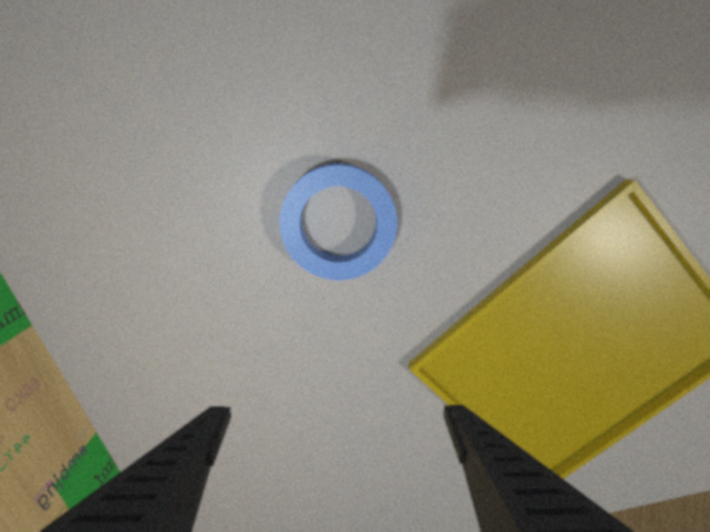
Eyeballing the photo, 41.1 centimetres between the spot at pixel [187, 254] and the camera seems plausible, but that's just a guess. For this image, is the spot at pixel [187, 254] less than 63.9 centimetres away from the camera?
yes
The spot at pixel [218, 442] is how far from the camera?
11.1 centimetres
